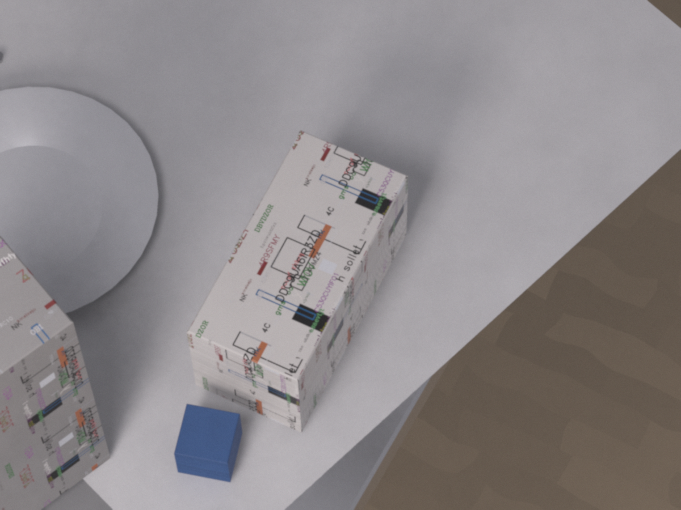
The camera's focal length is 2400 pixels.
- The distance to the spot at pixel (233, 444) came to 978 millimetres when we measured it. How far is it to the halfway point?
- It works out to 489 millimetres.
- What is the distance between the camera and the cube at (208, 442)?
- That's 975 millimetres.
